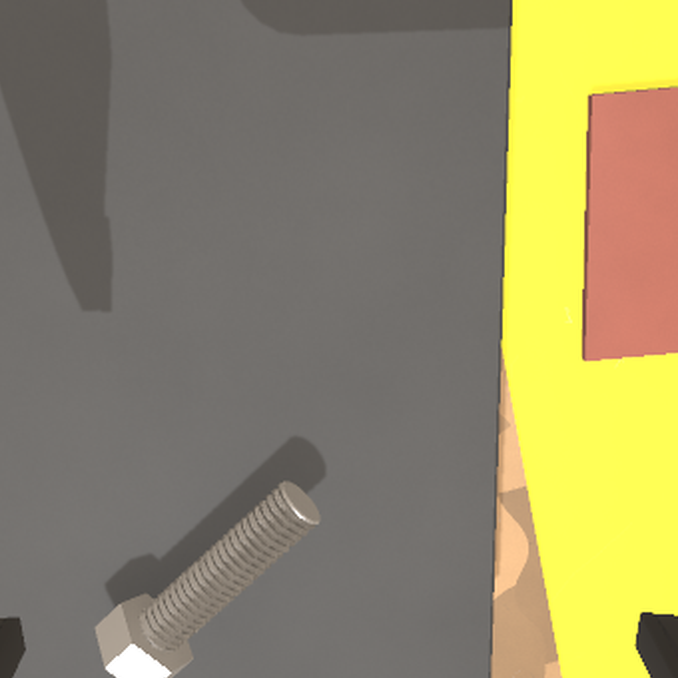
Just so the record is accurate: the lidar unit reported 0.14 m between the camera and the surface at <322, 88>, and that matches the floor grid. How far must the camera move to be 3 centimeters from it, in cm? 11 centimeters
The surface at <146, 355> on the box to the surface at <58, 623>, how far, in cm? 5.9 centimeters
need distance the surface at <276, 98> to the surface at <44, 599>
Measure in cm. 10.3 centimeters
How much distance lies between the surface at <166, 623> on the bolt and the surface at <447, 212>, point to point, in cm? 8.8 centimeters
